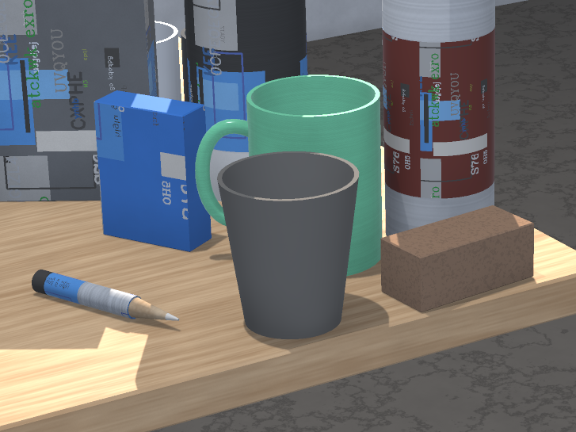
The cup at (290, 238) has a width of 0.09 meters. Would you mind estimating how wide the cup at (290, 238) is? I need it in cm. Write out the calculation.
Real size = 9.0 cm (from the question)
Answer: 9.0 cm
